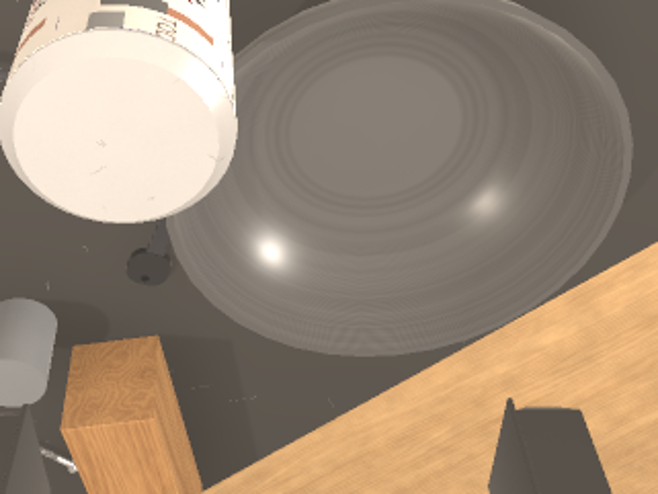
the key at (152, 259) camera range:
39 centimetres
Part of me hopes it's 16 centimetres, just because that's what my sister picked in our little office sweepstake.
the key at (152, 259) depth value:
39 centimetres
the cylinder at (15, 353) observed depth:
38 centimetres
